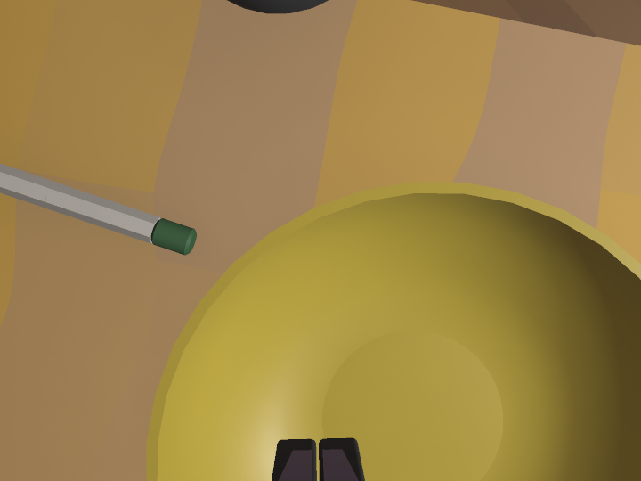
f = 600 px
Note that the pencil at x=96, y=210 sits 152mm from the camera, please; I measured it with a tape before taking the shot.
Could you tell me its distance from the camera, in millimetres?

152

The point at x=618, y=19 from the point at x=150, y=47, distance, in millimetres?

122

